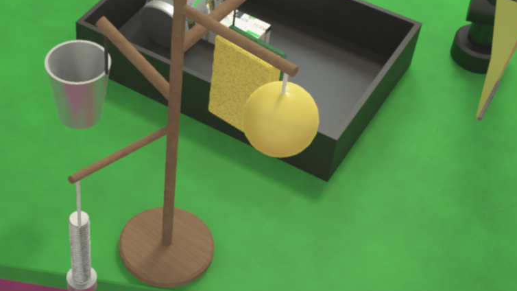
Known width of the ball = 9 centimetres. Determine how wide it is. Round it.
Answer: 9 centimetres
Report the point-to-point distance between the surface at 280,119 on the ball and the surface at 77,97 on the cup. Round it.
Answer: approximately 37 centimetres
